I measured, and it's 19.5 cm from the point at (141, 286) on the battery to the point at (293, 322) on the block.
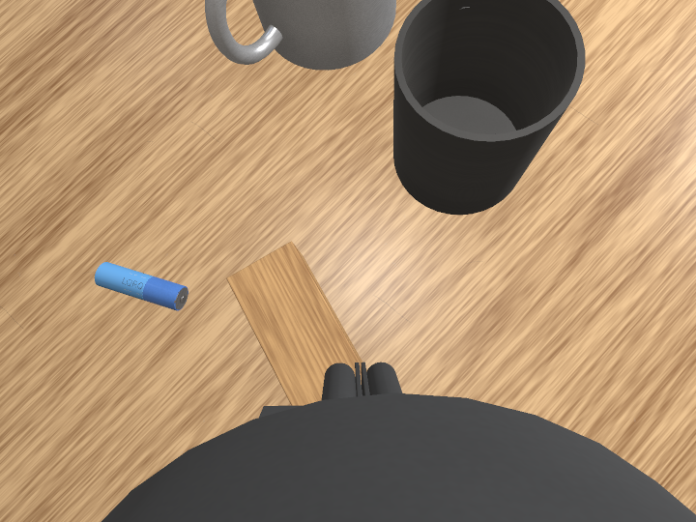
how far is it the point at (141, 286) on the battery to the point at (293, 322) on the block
19.5 cm

